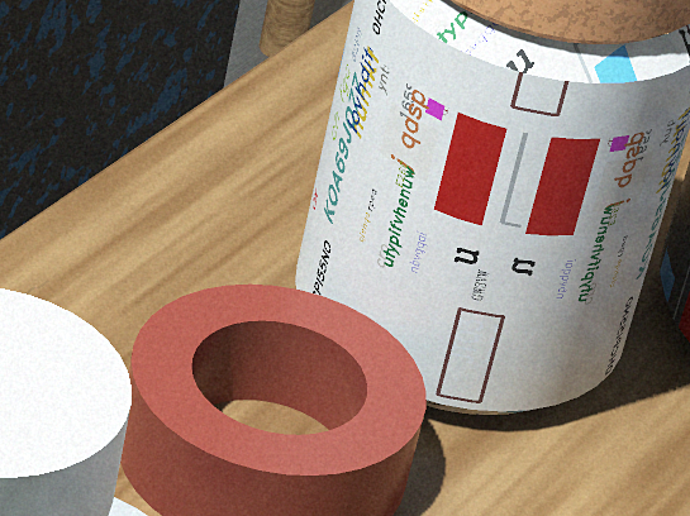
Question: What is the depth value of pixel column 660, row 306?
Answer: That's 0.641 metres.

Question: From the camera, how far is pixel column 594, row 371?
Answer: I'd estimate 0.601 metres.

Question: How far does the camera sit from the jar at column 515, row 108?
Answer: Somewhere near 0.553 metres.

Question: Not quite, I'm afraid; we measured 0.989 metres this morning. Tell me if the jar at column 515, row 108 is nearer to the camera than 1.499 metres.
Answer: Yes

